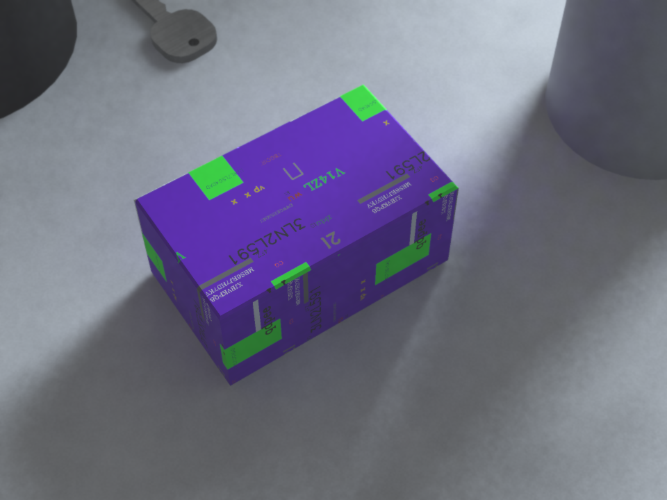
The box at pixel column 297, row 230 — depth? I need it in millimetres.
323 mm
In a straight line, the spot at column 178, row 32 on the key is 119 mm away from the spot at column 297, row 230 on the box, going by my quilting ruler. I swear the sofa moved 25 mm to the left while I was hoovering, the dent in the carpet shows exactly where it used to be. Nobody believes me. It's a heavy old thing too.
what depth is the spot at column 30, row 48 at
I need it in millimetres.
358 mm
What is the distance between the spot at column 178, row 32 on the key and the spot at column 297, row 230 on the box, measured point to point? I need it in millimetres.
119 mm
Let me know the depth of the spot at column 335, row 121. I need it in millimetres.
320 mm
